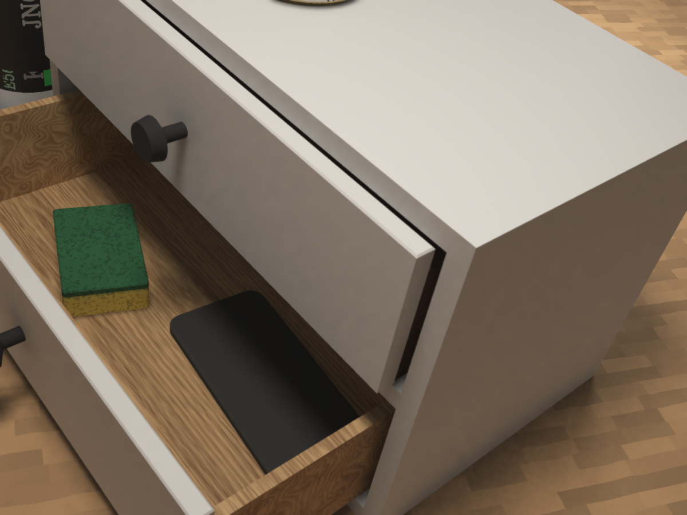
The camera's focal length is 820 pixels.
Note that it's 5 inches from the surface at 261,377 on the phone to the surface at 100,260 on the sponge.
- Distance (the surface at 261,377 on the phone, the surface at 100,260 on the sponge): 5 inches
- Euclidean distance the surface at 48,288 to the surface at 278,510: 7 inches
